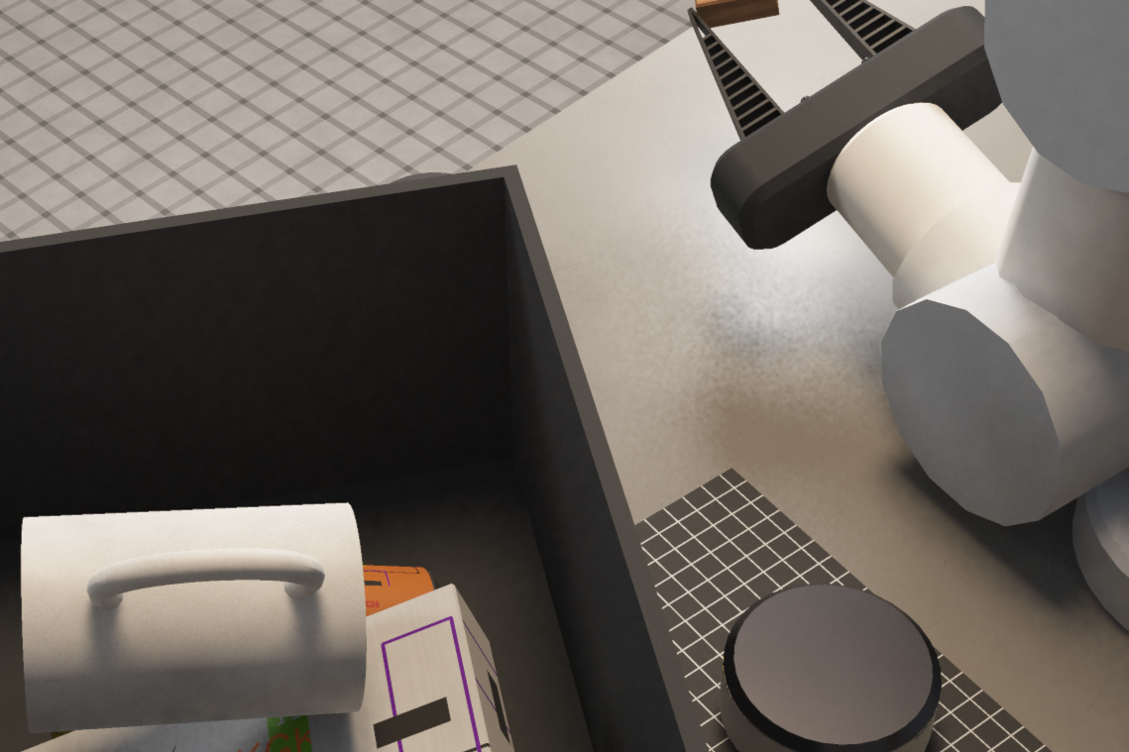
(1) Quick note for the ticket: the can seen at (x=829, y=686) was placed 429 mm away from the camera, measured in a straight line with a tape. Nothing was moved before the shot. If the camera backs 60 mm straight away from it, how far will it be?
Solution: It works out to 489 mm.
